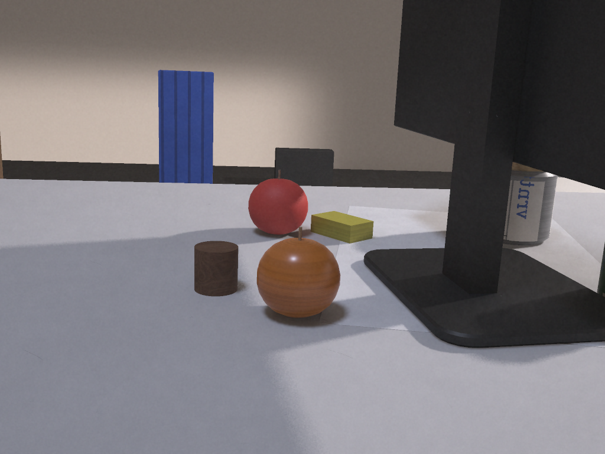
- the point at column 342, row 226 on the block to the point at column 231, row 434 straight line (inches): 15.9
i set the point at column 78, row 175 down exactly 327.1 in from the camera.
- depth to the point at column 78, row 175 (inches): 327.1
